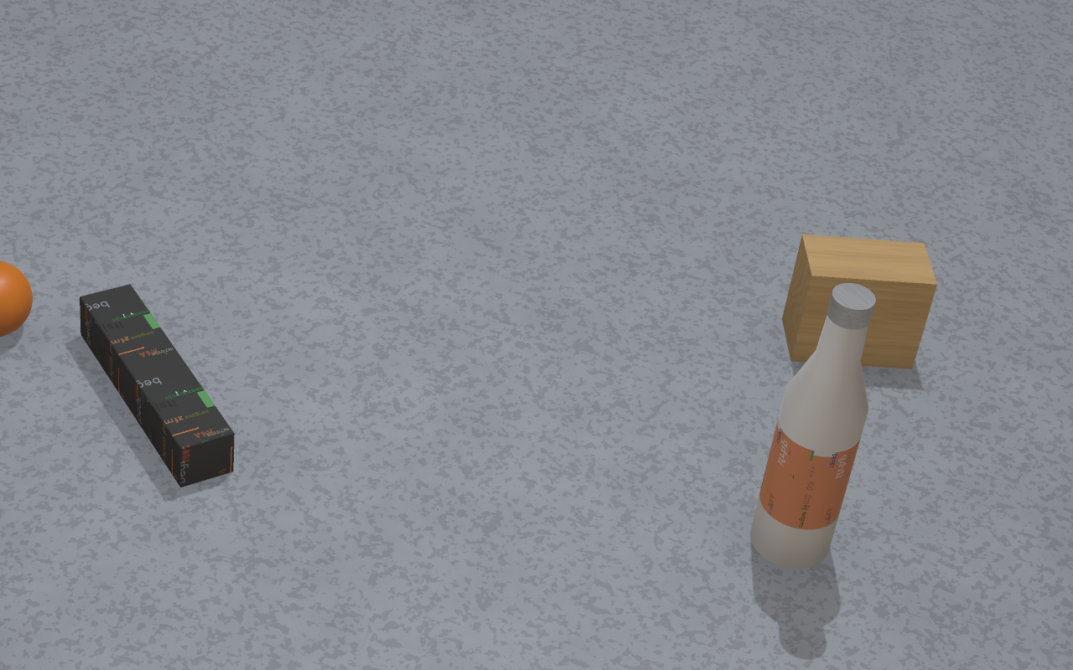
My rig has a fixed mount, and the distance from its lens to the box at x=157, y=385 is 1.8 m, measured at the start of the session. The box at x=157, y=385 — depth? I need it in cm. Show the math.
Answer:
Distance from the camera = 180.0 cm, as given
No estimate is needed, so the answer is 180.0 cm.
